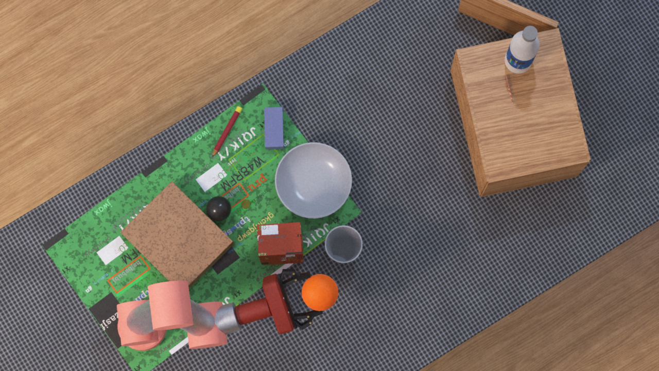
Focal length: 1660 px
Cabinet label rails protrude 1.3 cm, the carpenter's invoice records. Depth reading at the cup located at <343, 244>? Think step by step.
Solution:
Physical size ≈ 8.3 cm
Edges: (325, 244), (362, 244)
Apparent size = 362 - 325 = 37 px
Depth = focal length · physical size / apparent size = 1660 · 8.3 / 37 = 372.4 cm
